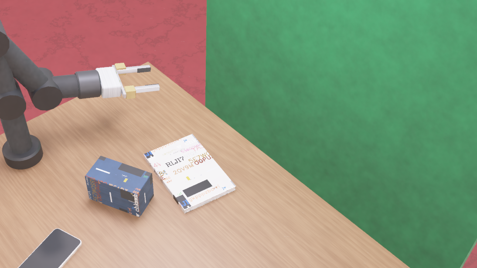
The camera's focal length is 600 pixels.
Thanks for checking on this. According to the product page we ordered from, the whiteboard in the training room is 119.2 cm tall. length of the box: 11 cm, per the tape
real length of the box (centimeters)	11
